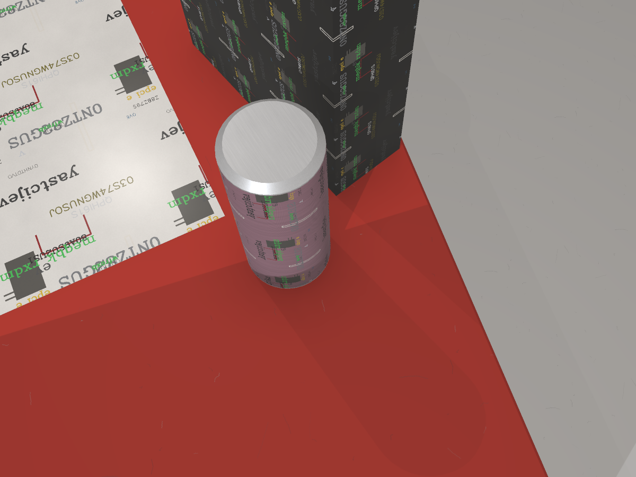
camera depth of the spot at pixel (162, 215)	0.48 m.
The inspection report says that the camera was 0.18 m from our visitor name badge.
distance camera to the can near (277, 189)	0.34 m.
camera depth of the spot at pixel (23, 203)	0.49 m.
